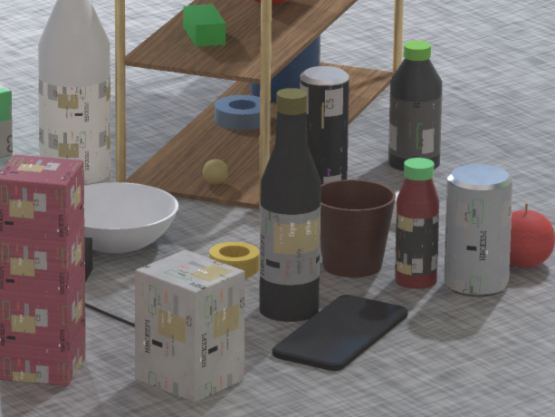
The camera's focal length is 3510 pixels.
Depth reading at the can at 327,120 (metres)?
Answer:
3.77 meters
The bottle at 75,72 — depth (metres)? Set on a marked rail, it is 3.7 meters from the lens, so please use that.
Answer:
3.7 meters
